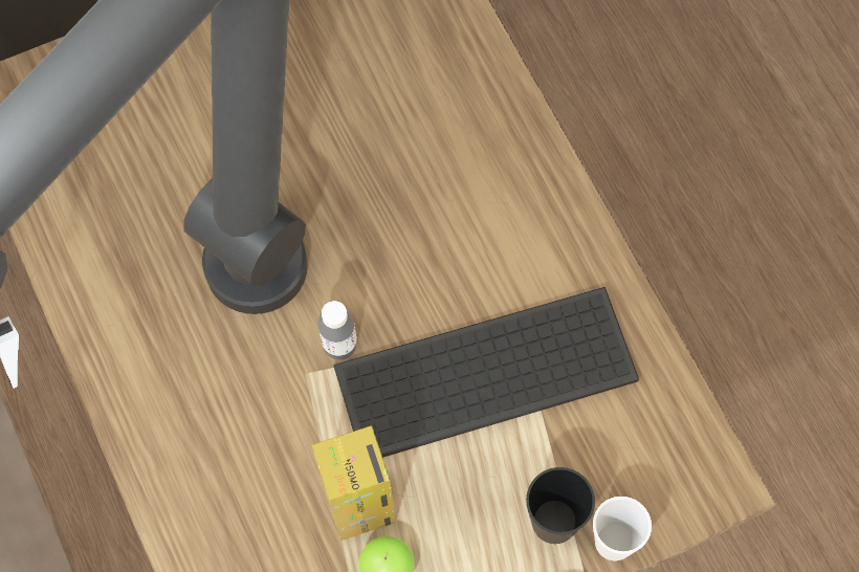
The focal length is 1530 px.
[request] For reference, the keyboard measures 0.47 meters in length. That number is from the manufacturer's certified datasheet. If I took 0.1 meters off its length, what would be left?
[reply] 0.37 meters
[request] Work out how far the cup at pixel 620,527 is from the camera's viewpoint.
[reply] 2.43 meters
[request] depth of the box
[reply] 2.18 meters
